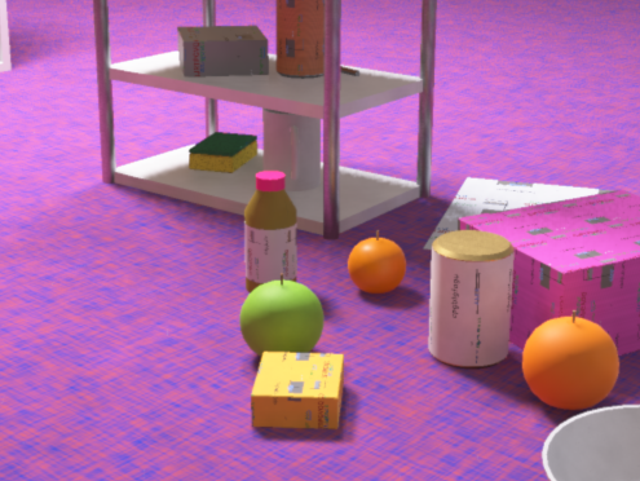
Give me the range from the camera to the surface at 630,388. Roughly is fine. Close to 40 inches.
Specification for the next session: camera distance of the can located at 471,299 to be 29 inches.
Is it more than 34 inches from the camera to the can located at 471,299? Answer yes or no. Yes
